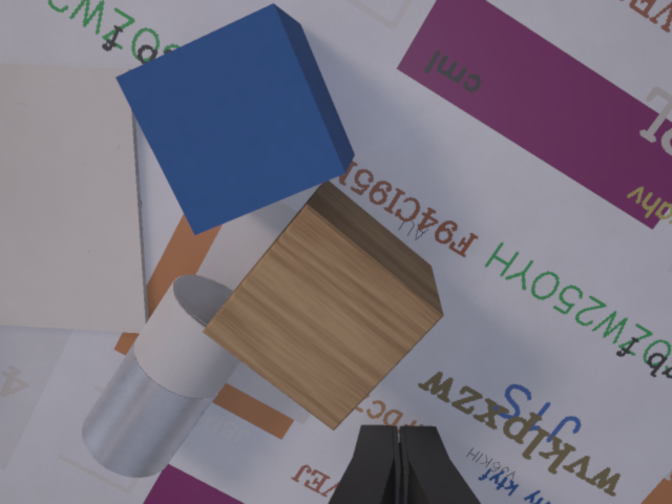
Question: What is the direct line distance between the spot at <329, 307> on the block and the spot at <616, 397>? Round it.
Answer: around 10 cm

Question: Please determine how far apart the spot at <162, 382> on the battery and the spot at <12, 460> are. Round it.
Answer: around 8 cm

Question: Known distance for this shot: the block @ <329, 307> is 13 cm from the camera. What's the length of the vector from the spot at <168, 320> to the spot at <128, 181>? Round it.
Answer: around 4 cm

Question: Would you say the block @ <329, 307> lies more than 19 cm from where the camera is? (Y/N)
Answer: N

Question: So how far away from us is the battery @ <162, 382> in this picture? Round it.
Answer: around 15 cm

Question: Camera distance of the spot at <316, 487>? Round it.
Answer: around 19 cm

